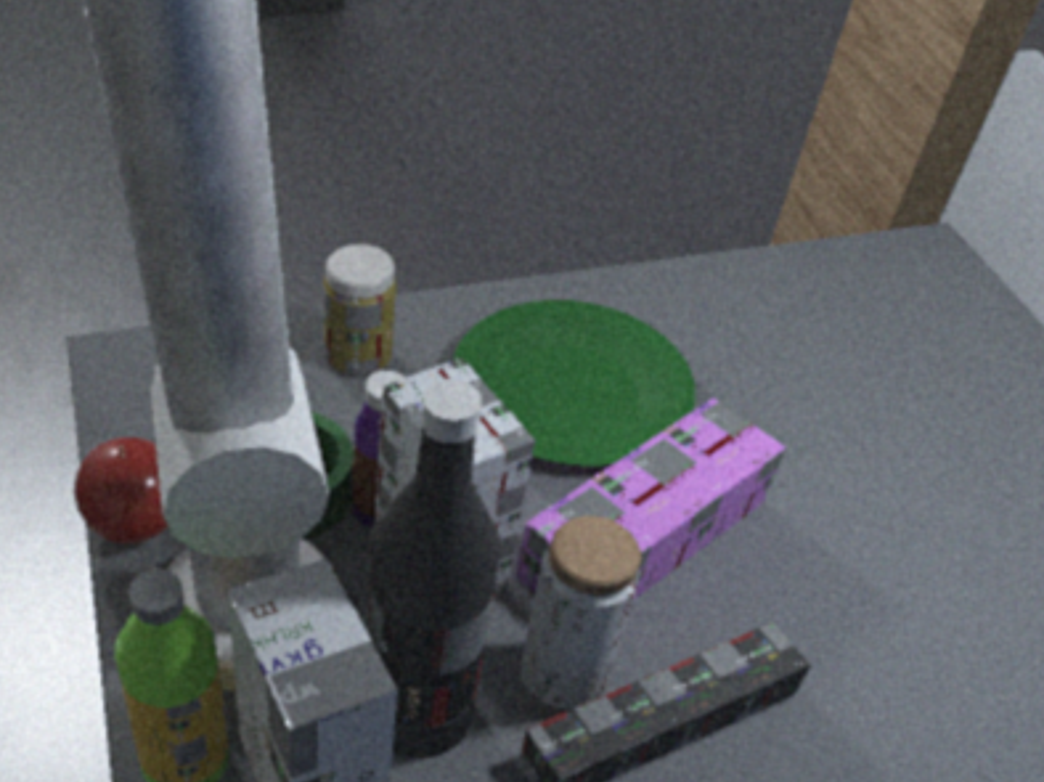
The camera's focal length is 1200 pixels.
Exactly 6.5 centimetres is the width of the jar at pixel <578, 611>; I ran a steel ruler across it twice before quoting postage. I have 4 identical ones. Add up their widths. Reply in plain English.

That would be 26 centimetres.

